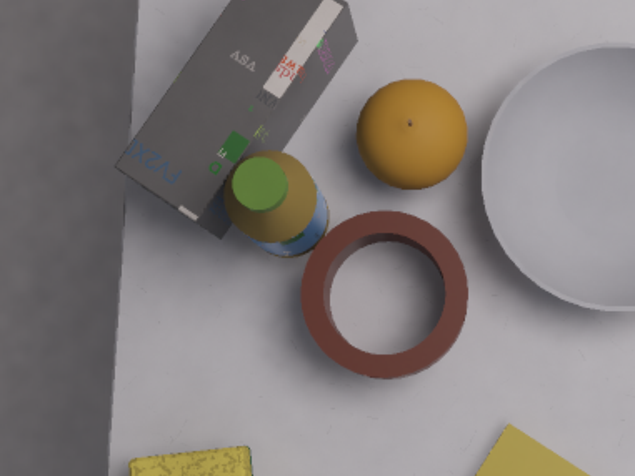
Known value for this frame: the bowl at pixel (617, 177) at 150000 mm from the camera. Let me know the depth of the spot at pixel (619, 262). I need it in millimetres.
938 mm
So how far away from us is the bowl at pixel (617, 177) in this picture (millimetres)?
Roughly 949 mm. The 150000 mm figure must have the wrong number or unit.
